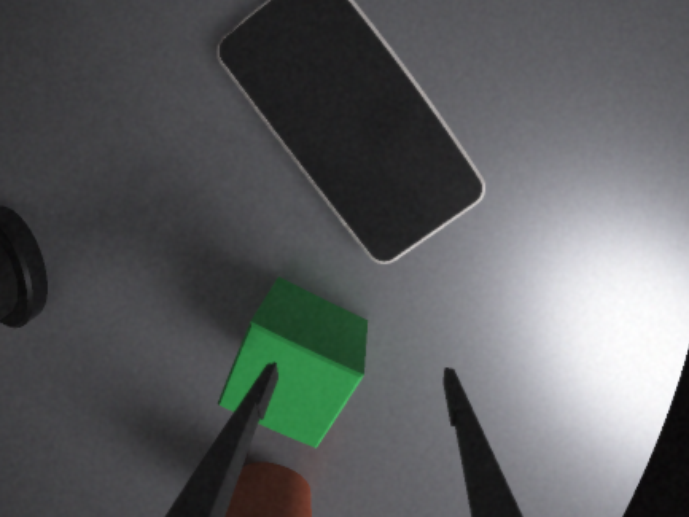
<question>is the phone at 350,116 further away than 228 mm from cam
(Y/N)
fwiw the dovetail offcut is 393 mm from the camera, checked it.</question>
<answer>N.</answer>
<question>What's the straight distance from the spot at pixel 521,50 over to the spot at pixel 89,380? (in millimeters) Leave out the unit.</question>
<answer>363</answer>
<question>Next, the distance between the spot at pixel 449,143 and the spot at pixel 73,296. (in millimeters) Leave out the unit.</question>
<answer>261</answer>
